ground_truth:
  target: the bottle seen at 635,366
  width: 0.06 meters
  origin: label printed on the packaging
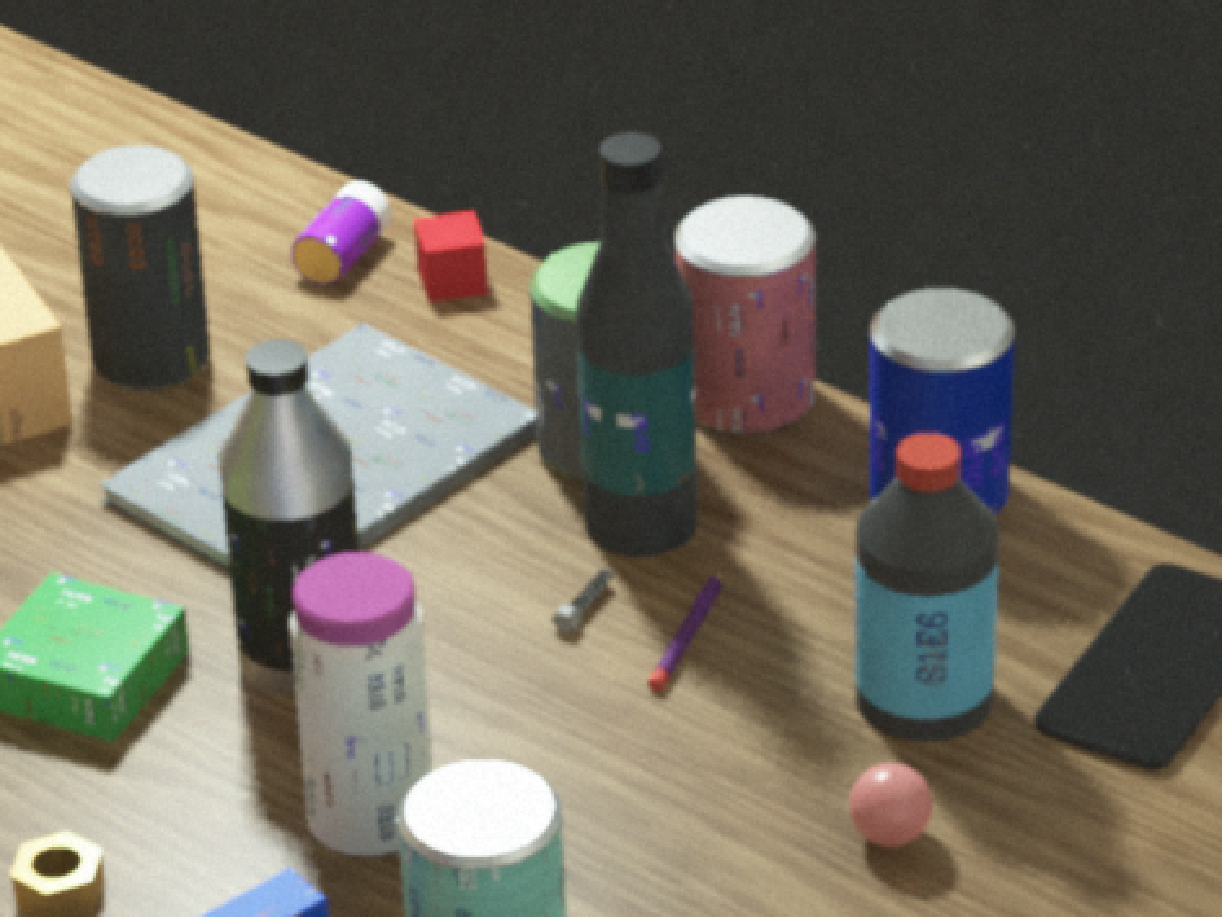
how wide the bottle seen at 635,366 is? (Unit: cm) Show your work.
Actual span: about 6.0 cm (as stated)
There's nothing to calculate: the width is 6.0 cm.
